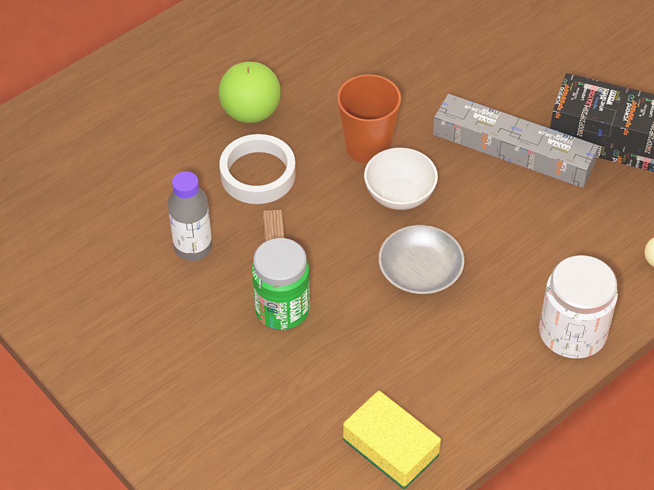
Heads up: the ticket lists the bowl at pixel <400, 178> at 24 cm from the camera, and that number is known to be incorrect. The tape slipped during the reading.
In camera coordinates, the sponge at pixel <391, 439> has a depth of 167 cm.
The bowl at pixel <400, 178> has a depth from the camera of 193 cm.
